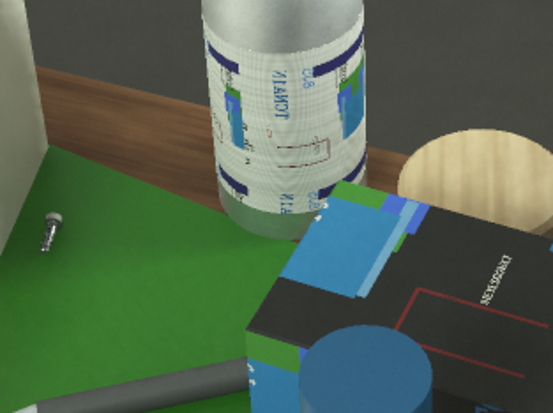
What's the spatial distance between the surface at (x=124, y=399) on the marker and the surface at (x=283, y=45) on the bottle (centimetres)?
14.4cm
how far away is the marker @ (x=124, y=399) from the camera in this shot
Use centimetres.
72.2cm
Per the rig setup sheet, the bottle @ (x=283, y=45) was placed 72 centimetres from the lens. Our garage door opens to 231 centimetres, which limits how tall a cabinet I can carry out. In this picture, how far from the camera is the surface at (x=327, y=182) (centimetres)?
77.4cm
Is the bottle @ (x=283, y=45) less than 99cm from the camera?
Yes
